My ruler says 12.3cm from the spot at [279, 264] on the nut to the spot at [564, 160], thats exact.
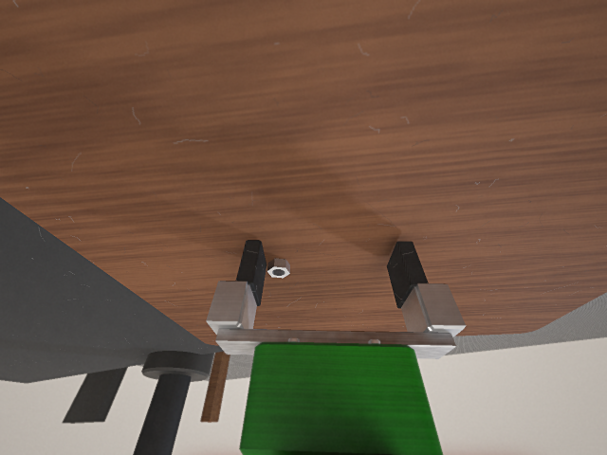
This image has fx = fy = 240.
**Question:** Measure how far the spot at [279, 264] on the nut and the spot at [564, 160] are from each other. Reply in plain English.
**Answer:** Straight line: 12.3cm.

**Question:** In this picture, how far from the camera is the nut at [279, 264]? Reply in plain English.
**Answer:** 12.7cm from the camera.

